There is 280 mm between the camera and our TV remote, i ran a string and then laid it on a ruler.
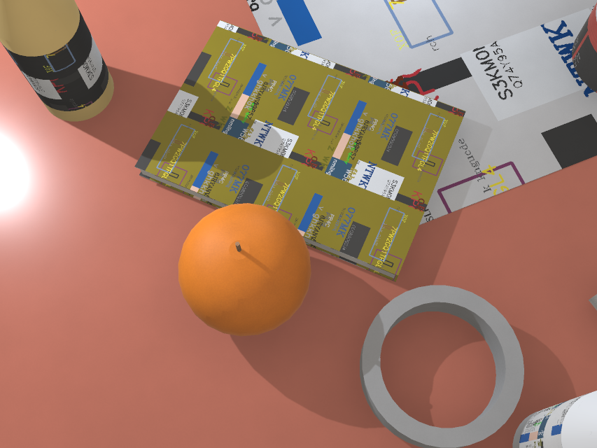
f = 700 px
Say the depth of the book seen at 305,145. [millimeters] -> roughly 486 mm
